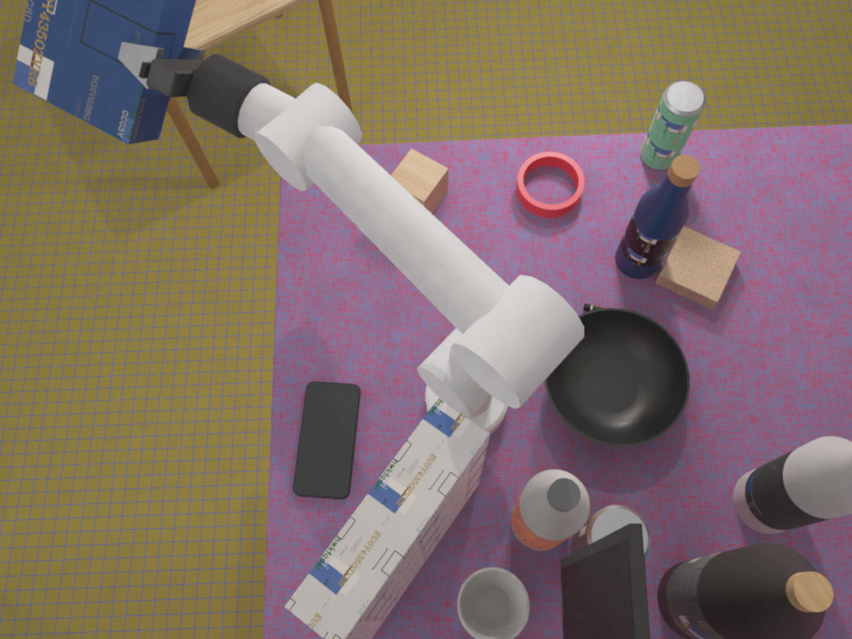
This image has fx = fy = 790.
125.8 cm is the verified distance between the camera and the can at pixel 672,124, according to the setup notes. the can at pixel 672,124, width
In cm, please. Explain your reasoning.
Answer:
Depth ≈ 125.8 cm (given)
Endpoints: (654, 116), (690, 134)
Size in pixels = sqrt((690 - 654)^2 + (134 - 116)^2) = 40 px
Real size = depth * size in pixels / focal length = 125.8 * 40 / 790 = 6.4 cm
